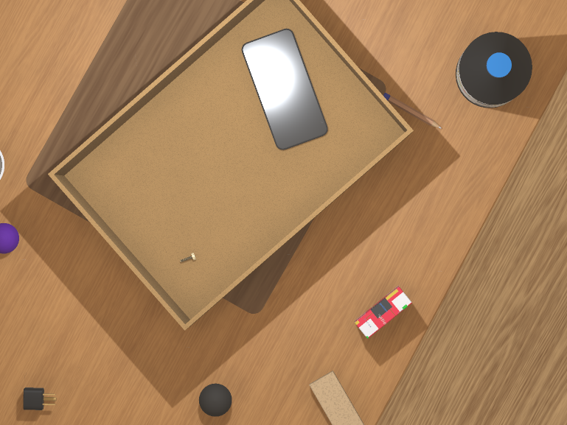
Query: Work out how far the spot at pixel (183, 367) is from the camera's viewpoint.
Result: 4.76 metres
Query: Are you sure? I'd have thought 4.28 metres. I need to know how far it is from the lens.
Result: 4.76 metres
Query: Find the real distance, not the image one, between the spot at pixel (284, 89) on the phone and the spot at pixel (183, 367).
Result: 0.38 metres
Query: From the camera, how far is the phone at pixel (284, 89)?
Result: 4.74 metres
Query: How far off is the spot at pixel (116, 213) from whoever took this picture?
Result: 4.76 metres
